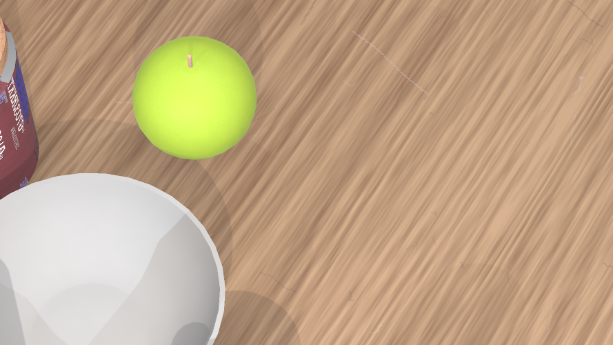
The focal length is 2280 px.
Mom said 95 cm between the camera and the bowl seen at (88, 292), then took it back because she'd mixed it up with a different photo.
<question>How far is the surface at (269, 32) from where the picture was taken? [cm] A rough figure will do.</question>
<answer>142</answer>
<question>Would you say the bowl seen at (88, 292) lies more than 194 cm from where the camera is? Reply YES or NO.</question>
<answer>NO</answer>
